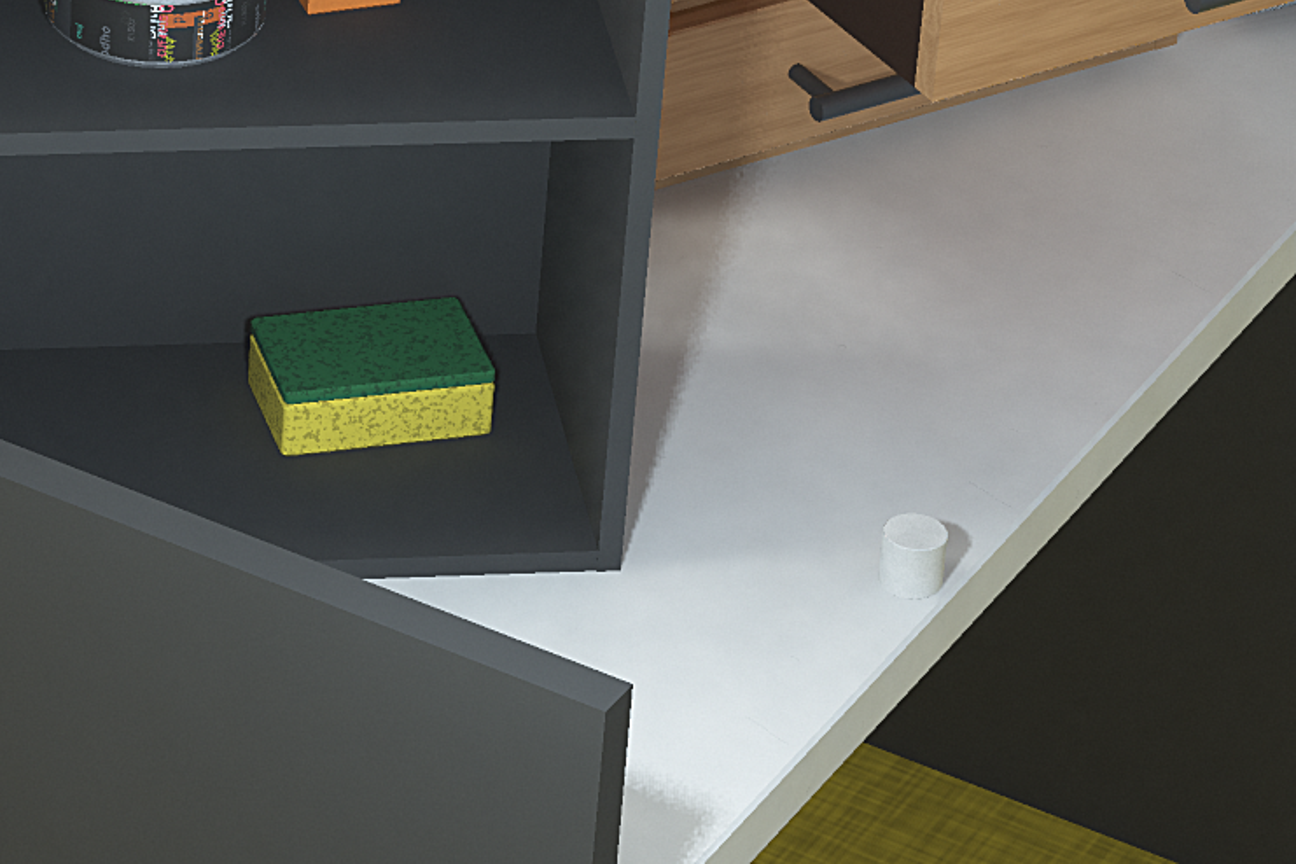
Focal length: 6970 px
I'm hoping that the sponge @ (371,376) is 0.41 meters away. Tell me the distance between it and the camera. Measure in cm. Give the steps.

Physical span ≈ 9.5 cm
Edges: (253, 389), (489, 363)
Span in the image = √((489 − 253)² + (389 − 363)²) = 237 px
Distance from the camera = focal length × physical span ÷ span in the image = 6970 × 9.5 ÷ 237 = 279.4 cm
